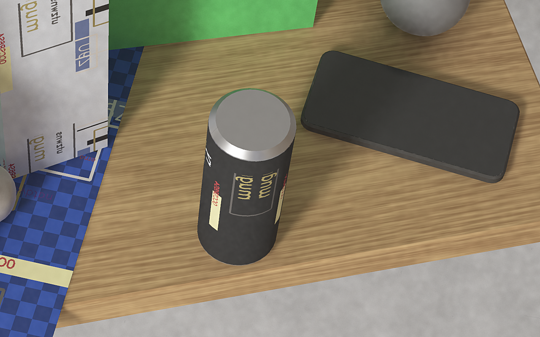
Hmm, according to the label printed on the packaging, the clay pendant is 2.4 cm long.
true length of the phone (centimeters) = 15
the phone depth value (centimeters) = 110
